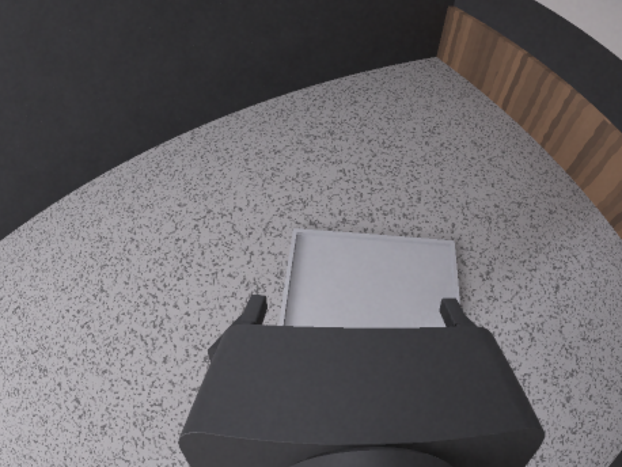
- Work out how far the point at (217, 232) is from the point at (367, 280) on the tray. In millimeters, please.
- 250 millimetres
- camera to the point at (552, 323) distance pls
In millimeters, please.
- 420 millimetres
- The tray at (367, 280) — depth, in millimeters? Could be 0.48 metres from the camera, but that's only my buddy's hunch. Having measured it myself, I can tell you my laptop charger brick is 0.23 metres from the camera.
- 477 millimetres
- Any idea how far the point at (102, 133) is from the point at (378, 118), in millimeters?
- 562 millimetres
